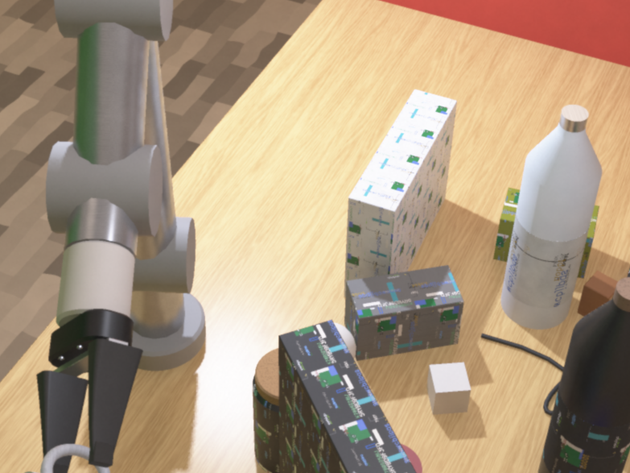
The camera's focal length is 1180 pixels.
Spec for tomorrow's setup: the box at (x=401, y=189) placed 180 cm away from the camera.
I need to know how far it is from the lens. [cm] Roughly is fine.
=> Roughly 141 cm
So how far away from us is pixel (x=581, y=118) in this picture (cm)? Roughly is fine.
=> Roughly 129 cm
